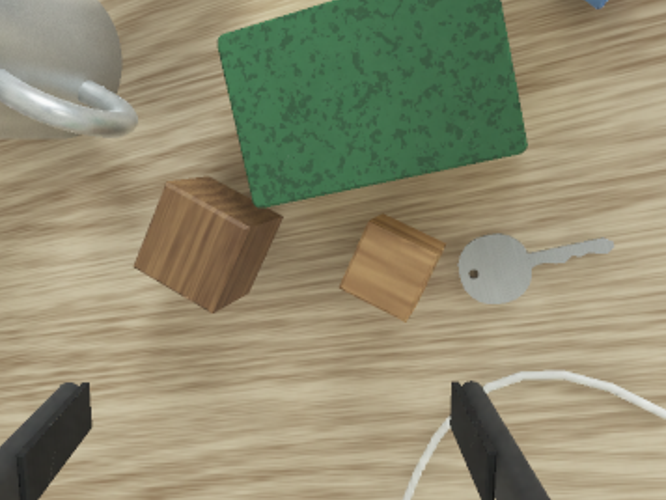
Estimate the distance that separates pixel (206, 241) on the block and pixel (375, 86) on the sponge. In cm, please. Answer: About 8.6 cm.
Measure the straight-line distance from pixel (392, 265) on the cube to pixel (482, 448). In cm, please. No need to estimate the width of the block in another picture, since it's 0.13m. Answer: About 13.5 cm.
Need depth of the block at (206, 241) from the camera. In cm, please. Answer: About 24.7 cm.
